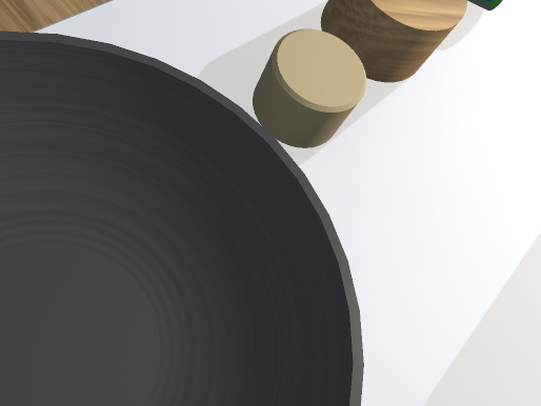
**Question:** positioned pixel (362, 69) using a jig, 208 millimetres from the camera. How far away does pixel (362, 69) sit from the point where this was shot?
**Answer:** 208 millimetres

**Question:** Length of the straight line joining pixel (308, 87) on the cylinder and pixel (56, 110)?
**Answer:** 83 millimetres

